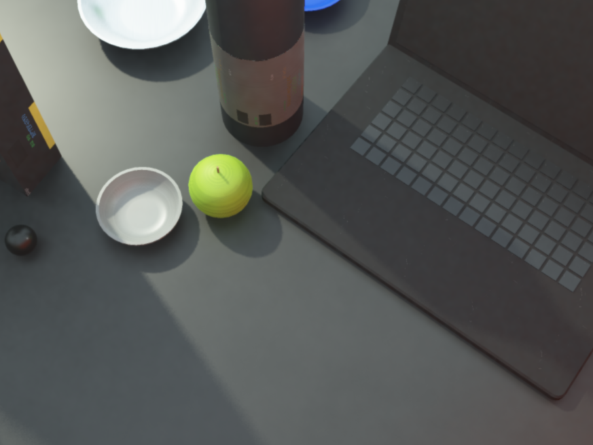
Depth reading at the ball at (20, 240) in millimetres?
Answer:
835 mm
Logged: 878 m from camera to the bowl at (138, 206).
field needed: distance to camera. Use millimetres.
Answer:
That 878 m doesn't fit this picture. I'd estimate 878 mm.
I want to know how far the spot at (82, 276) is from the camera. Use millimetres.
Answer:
850 mm
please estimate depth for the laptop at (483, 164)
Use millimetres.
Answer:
888 mm
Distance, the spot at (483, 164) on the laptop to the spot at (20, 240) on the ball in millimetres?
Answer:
468 mm
